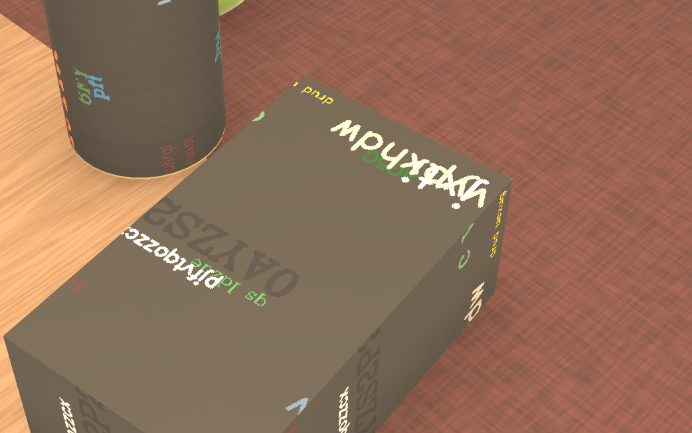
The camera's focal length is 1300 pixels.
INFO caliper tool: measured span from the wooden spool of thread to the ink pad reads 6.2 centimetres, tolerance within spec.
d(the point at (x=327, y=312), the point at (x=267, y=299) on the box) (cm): 2
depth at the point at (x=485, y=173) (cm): 44
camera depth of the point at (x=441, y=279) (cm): 43
